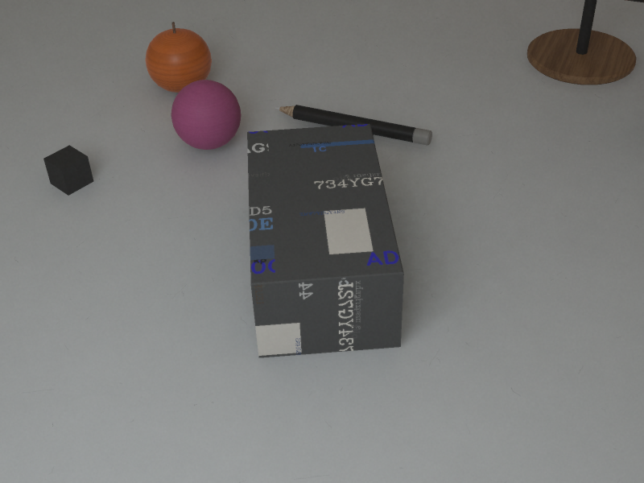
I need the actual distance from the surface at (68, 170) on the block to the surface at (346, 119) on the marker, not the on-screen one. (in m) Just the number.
0.235
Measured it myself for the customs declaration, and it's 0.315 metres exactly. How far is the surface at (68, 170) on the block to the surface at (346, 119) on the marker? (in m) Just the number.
0.315
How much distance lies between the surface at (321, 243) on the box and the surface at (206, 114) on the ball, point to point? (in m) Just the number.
0.283
